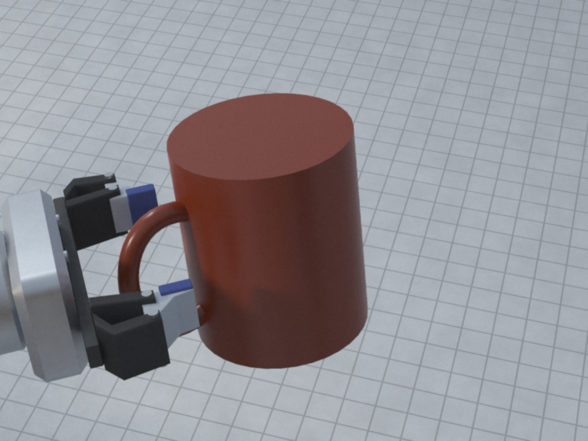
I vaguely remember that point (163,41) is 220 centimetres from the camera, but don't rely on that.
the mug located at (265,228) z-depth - 50.4 centimetres.
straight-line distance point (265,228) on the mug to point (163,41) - 206.8 centimetres.
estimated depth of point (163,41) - 251.7 centimetres.
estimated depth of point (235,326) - 53.7 centimetres.
